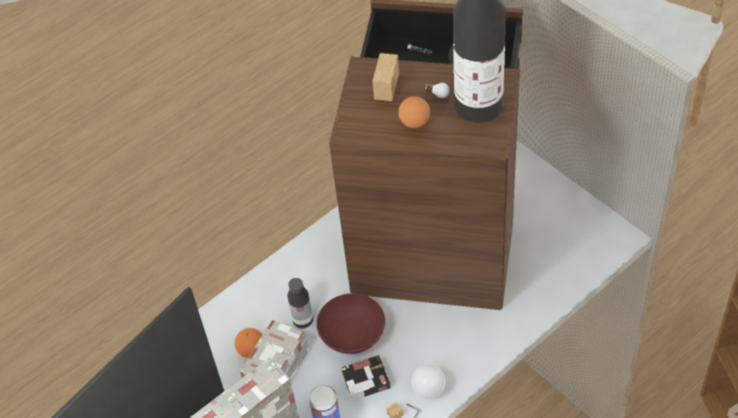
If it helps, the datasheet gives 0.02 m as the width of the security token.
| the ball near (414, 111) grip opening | 0.05 m |
